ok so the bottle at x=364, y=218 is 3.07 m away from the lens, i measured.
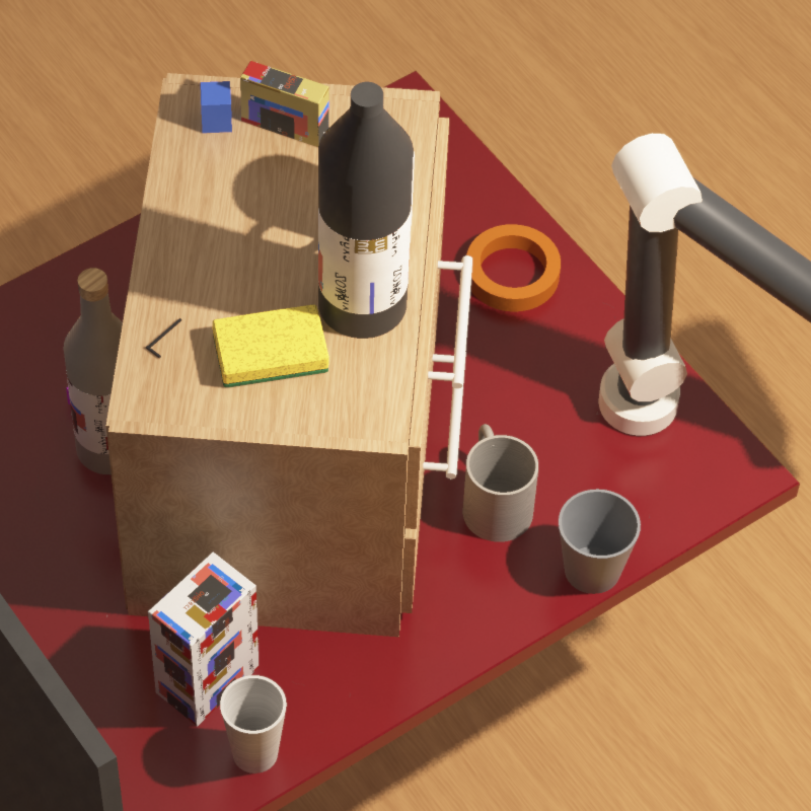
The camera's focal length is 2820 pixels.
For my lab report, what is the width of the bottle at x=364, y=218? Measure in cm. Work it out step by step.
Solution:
Distance from the camera: about 307.0 cm, as given
Endpoints: (318, 210), (411, 210)
Apparent span = 411 - 318 = 93 px
Actual span = distance from the camera * apparent span / focal length = 307.0 * 93 / 2820 = 10.1 cm
